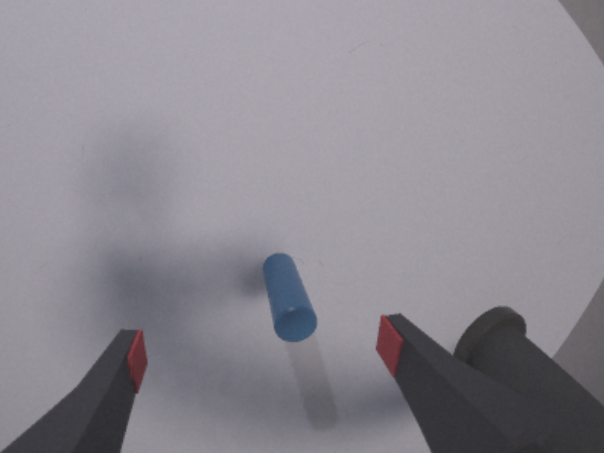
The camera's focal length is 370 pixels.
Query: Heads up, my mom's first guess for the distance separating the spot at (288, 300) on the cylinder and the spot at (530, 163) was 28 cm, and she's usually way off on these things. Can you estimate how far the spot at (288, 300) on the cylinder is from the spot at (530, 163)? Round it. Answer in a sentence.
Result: That's roughly 27 cm.
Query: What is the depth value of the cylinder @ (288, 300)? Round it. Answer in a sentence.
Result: It's 21 cm away.
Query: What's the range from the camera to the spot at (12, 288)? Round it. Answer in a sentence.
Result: It's 25 cm away.
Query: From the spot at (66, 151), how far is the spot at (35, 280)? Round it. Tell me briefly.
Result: approx 12 cm
